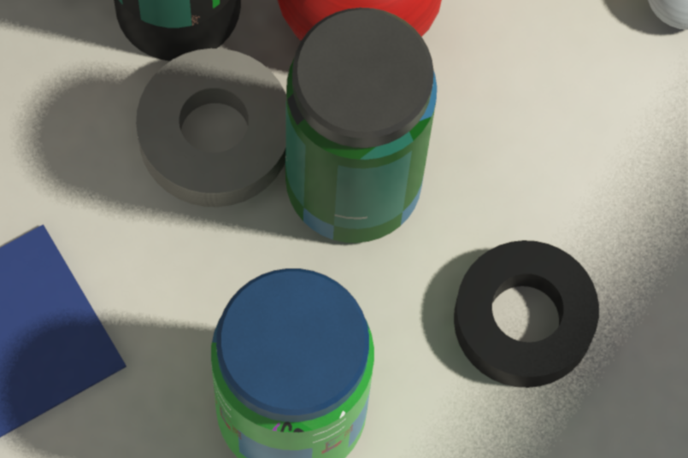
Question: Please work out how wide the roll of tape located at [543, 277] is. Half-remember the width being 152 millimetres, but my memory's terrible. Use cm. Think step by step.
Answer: Distance from the camera ≈ 106.0 cm
Edges: (460, 286), (590, 340)
Size in pixels = √((590 − 460)² + (340 − 286)²) = 141 px
Focal length ≈ 2370 px
Real size = distance from the camera × size in pixels / focal length = 106.0 × 141 / 2370 = 6.3 cm
